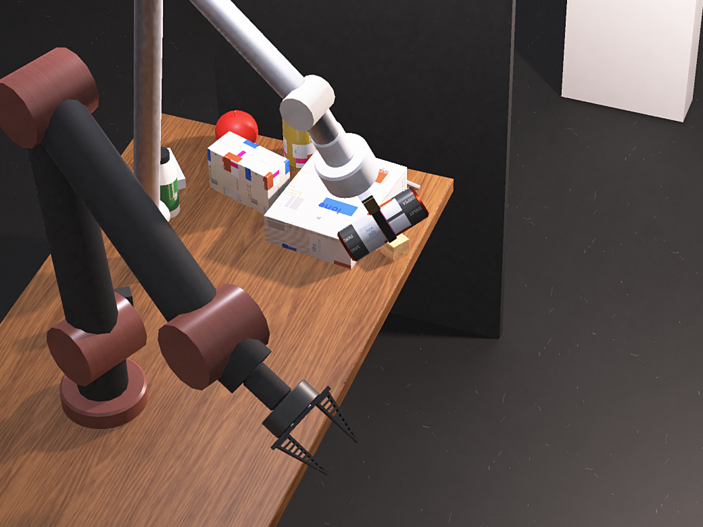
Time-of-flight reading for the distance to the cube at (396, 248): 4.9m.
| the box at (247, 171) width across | 0.2m |
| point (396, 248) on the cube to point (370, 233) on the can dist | 0.5m |
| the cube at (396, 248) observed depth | 4.9m |
